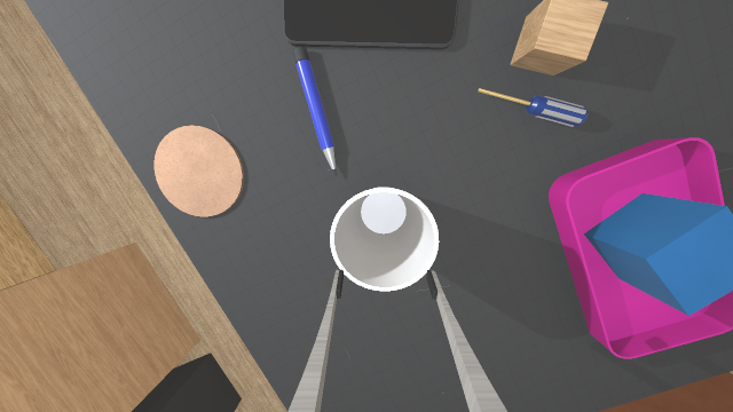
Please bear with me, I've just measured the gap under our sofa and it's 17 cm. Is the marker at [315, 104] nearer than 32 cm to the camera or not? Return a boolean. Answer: True
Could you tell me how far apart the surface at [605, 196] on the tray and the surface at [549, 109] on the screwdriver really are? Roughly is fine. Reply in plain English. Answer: 10 cm or so.
